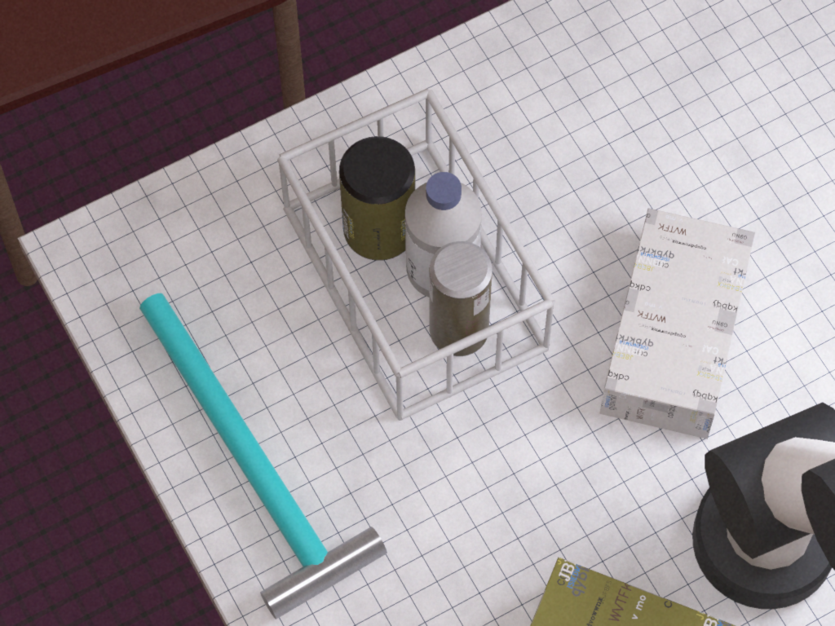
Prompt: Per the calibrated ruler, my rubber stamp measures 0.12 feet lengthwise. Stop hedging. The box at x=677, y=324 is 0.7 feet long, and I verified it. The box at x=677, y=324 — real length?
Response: 0.7 feet

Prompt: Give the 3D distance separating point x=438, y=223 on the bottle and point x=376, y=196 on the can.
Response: 0.2 feet

